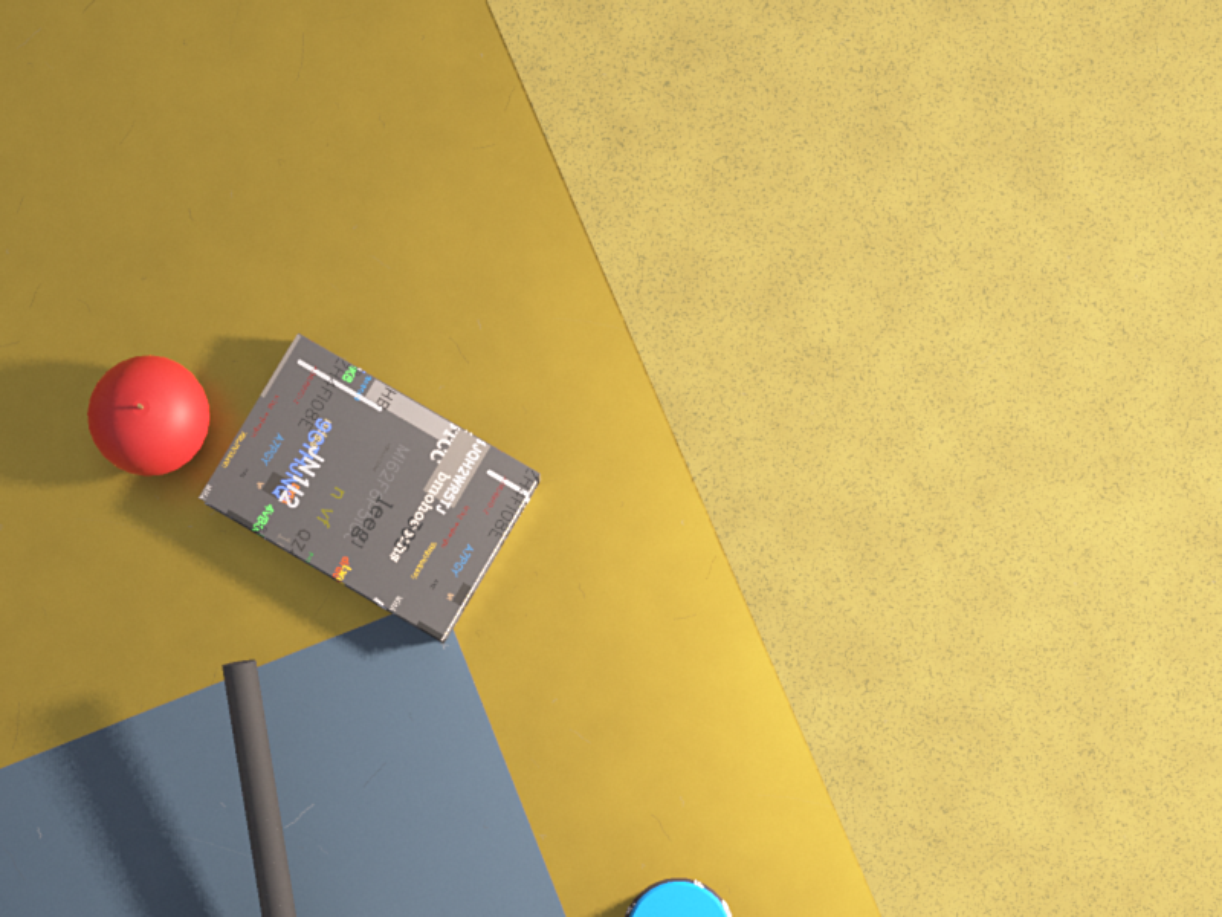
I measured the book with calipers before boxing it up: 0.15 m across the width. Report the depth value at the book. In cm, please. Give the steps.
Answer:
Physical span ≈ 15.0 cm (as stated)
Edge pixels: (321, 572), (419, 404)
Apparent span = √((419 − 321)² + (572 − 404)²) = 194 px
Focal length ≈ 3650 px
Depth = focal length × physical span ÷ apparent span = 3650 × 15.0 ÷ 194 = 282.2 cm
